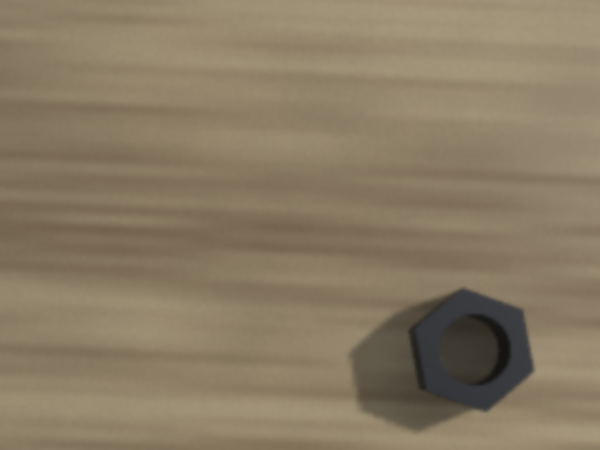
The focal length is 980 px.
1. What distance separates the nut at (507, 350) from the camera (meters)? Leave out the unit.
0.174
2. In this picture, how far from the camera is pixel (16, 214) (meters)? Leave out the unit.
0.183
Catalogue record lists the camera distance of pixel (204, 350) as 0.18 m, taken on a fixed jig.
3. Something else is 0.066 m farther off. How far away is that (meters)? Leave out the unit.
0.246
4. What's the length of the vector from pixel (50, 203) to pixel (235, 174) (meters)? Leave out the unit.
0.035
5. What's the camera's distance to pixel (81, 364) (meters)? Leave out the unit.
0.179
